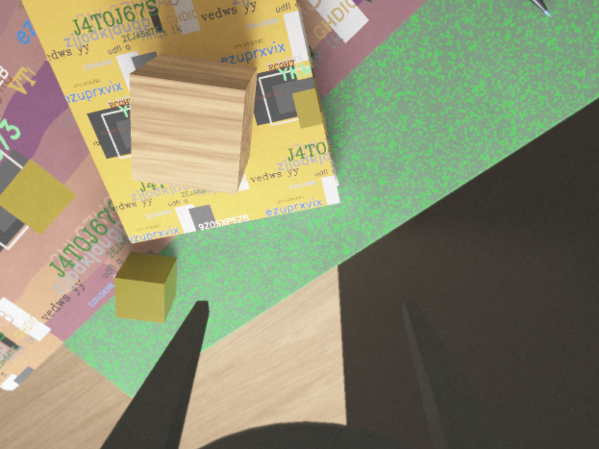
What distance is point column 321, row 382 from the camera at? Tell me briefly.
Close to 60.5 in.
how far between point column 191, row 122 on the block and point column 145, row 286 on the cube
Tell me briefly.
Estimated: 5.7 in.
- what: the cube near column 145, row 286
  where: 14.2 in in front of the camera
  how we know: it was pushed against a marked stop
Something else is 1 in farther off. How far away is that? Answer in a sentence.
That comes to 15.2 in.
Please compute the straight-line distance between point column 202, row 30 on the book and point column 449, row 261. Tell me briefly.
29.2 in
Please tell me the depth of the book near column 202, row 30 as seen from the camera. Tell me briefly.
Depth: 11.2 in.
